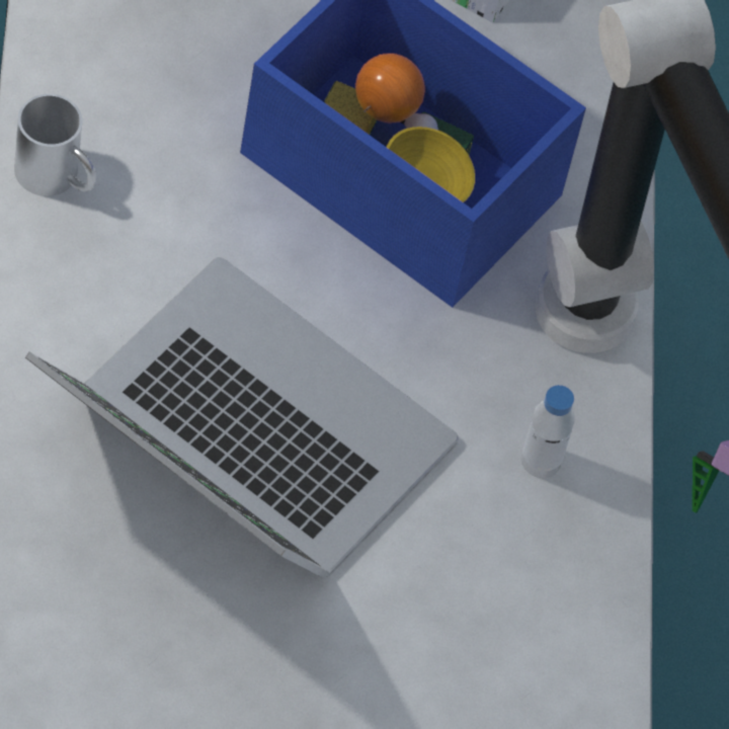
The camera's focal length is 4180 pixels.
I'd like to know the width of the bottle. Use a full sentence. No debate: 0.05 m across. In reality, the bottle is 0.05 m wide.
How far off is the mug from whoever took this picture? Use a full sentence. The camera sees the mug at a depth of 5.18 m.
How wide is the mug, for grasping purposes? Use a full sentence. The true width of the mug is 0.08 m.
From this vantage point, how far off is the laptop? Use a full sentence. In camera coordinates, the laptop has a depth of 5.12 m.
